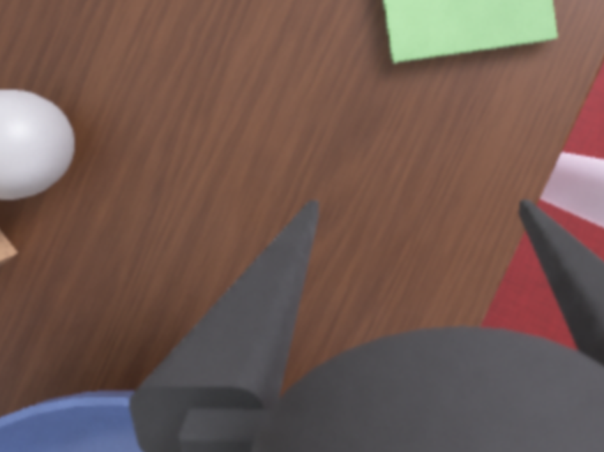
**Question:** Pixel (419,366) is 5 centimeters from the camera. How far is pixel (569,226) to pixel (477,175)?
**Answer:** I get 78.3 centimeters.

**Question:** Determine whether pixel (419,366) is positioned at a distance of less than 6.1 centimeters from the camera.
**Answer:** yes

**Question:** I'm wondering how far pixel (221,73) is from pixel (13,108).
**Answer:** 5.9 centimeters

